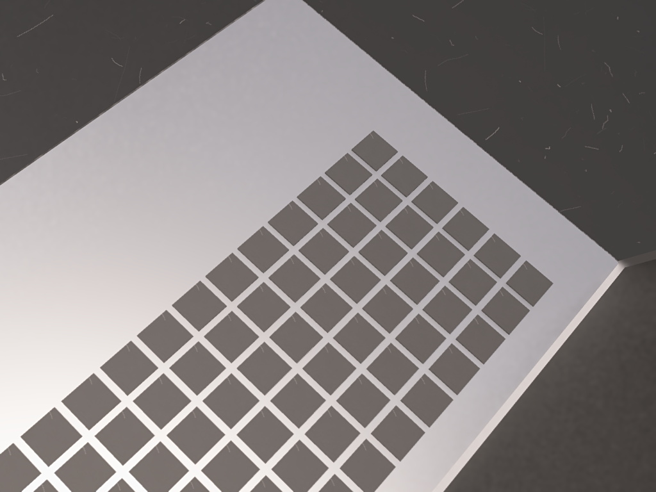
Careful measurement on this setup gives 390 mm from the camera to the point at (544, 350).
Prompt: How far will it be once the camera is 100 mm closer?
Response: 290 mm

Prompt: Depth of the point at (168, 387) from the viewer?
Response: 352 mm

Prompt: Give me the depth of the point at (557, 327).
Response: 397 mm

